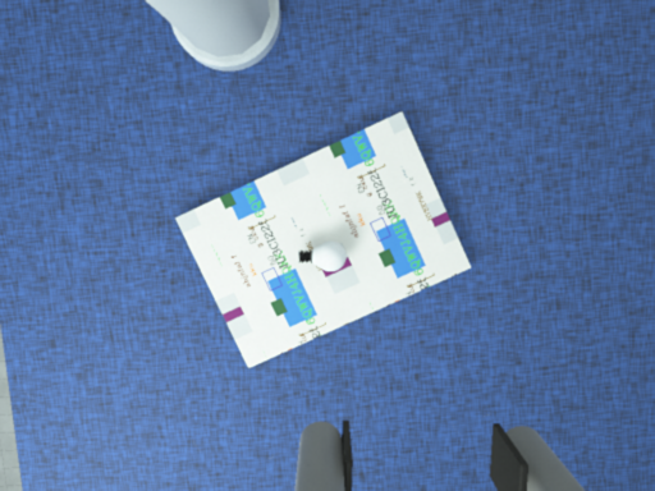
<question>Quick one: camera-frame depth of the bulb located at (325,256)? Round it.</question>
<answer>44 cm.</answer>
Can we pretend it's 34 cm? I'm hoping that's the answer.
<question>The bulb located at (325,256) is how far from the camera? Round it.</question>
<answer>Somewhere near 44 cm.</answer>
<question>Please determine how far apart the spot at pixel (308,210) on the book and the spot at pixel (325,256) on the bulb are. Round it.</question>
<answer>Roughly 5 cm.</answer>
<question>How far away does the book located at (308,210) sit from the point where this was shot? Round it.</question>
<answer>Estimated at 46 cm.</answer>
